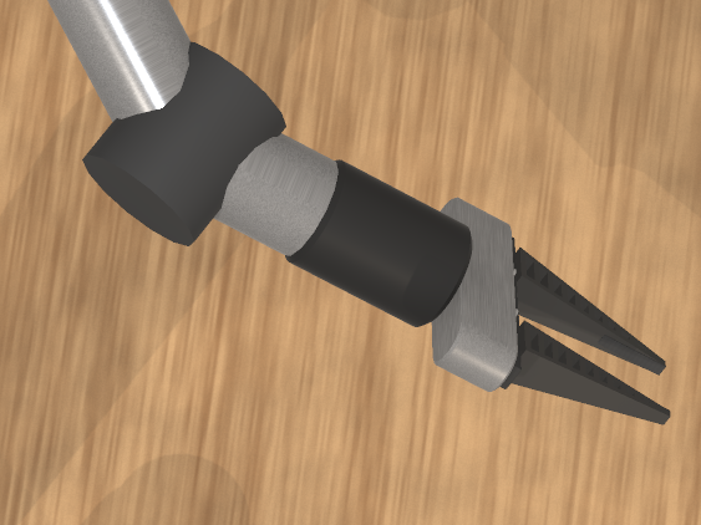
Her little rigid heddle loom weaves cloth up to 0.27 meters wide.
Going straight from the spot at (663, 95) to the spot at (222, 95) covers 0.34 meters.
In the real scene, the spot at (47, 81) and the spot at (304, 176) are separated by 0.26 meters, point to point.
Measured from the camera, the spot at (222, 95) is 2.27 meters away.
